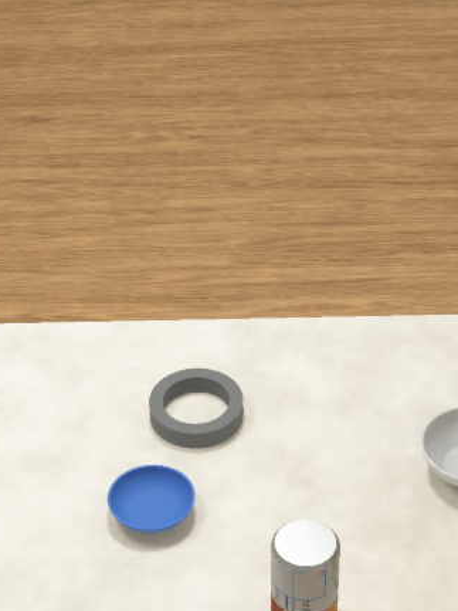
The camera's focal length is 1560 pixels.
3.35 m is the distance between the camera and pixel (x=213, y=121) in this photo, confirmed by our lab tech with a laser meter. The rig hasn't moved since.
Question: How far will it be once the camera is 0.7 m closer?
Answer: Going by the figure you gave, it's 2.65 m.

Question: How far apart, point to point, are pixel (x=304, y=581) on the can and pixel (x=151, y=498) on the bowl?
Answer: The segment joining pixel (x=304, y=581) on the can and pixel (x=151, y=498) on the bowl has a length of 0.27 m.

